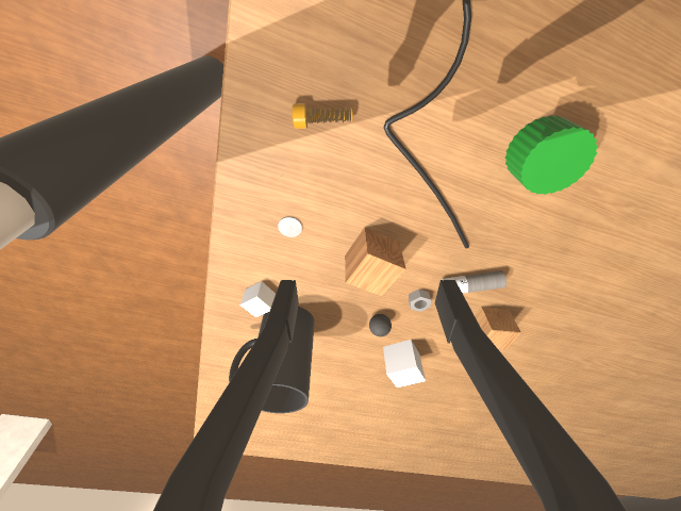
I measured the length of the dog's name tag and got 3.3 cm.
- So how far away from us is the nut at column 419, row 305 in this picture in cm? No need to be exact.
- approx. 40 cm
